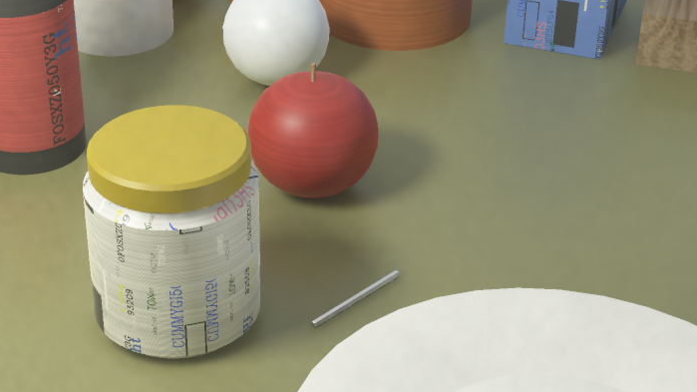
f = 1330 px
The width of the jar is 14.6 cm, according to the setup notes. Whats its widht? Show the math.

Actual size = 14.6 cm (as stated)
No estimate is needed, so the answer is 14.6 cm.
